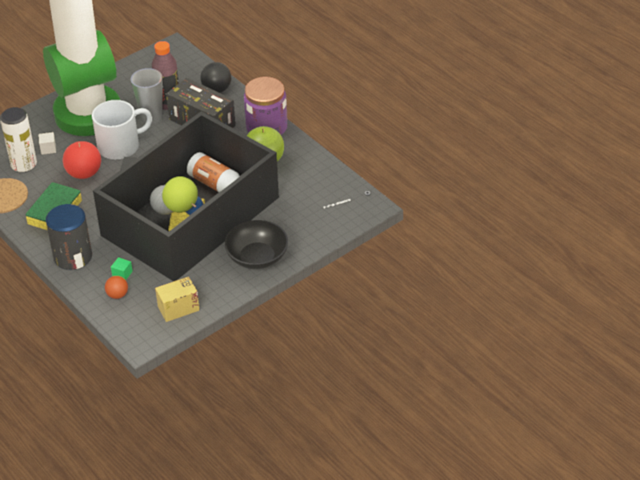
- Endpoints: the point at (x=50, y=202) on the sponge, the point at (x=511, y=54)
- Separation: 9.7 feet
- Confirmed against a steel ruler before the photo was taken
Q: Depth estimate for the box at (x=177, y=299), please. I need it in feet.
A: 12.3 feet.
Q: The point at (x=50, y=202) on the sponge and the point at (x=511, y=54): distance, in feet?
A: 9.7 feet.
